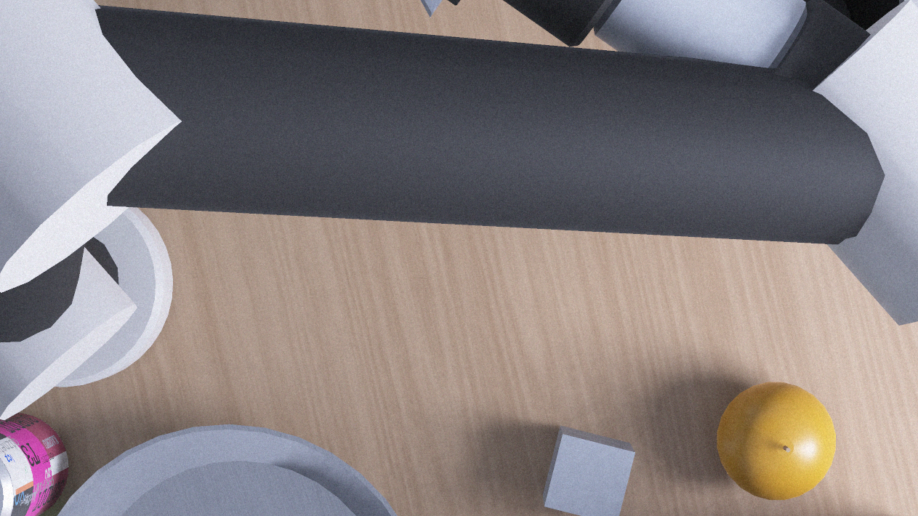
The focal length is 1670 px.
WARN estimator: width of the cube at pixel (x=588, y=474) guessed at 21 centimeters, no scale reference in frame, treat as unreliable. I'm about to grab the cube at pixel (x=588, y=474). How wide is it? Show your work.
Distance ≈ 97.6 cm
Opposite edges: (550, 465), (627, 484)
Size in pixels = √((627 - 550)² + (484 - 465)²) = 79 px
Actual size = distance · size in pixels / focal length = 97.6 · 79 / 1670 = 4.6 cm
